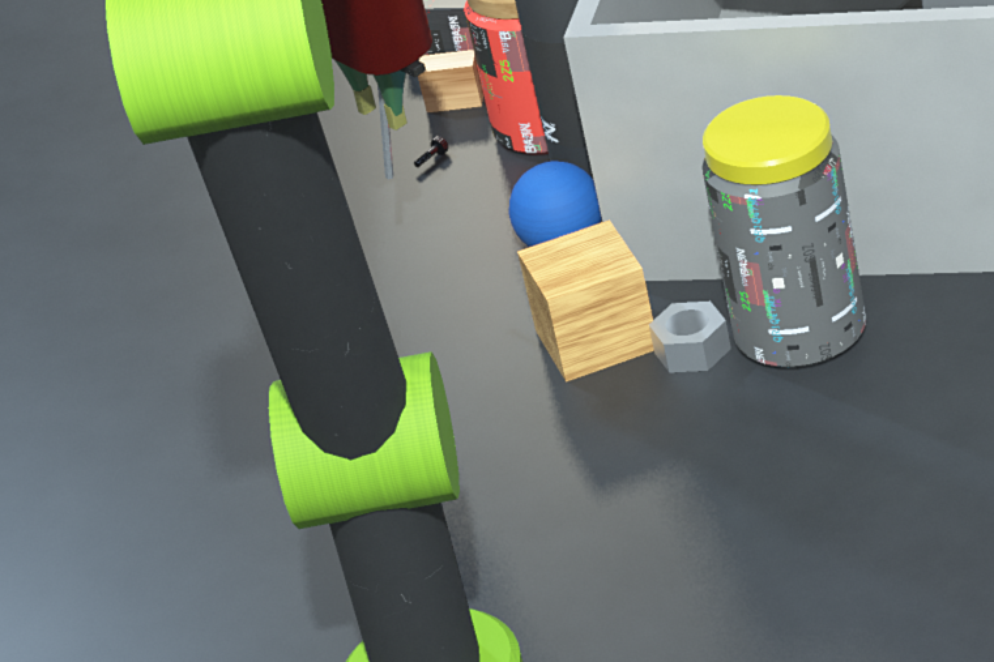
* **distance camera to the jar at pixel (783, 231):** 160 cm.
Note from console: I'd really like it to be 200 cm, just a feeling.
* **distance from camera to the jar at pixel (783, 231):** 160 cm.
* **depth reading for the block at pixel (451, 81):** 194 cm.
